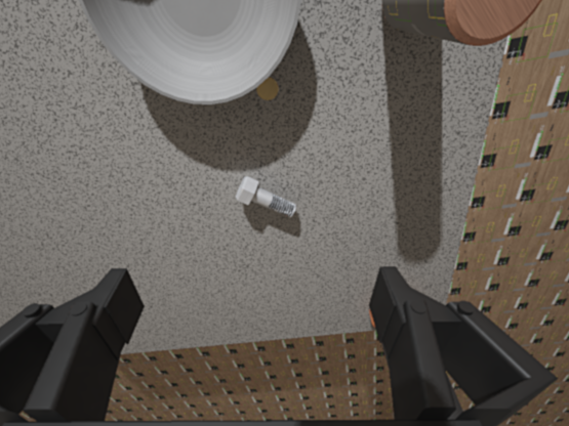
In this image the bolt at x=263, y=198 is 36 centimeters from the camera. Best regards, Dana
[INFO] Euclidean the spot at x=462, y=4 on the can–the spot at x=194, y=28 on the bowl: 22 centimeters
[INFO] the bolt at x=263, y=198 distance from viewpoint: 36 centimeters
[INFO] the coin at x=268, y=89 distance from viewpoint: 31 centimeters
